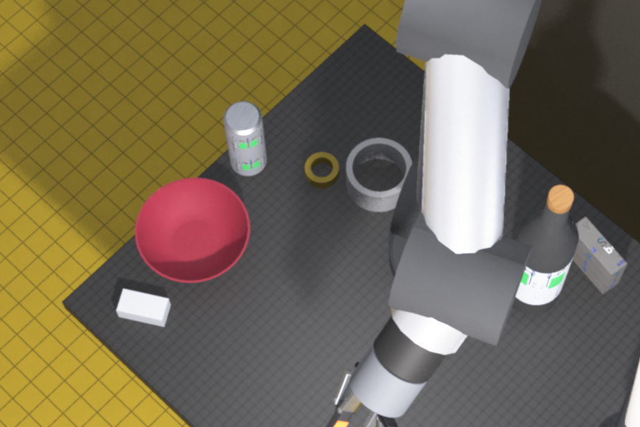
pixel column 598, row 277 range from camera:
2 meters
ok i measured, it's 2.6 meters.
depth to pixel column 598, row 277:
2.6 meters
